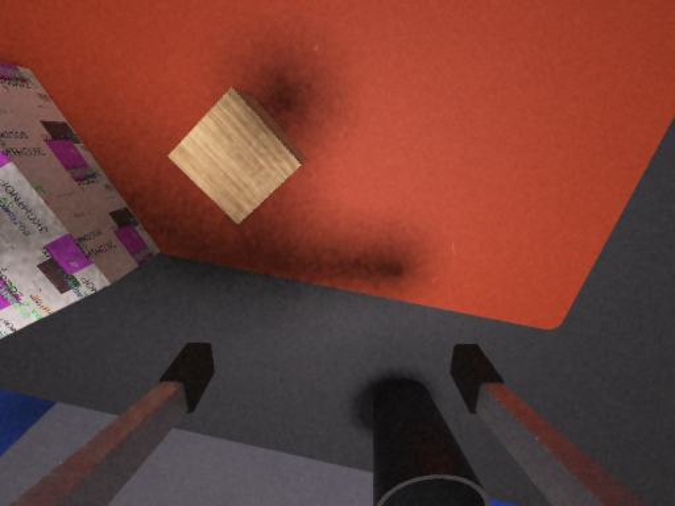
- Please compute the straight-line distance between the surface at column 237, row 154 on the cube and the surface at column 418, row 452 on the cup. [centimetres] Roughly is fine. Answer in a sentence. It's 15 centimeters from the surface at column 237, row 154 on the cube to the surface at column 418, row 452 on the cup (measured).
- Going straight from the surface at column 237, row 154 on the cube to the surface at column 418, row 452 on the cup covers 15 centimeters.
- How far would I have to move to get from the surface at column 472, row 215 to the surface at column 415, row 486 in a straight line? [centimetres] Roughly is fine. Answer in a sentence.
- The surface at column 472, row 215 and the surface at column 415, row 486 are 15 centimeters apart.
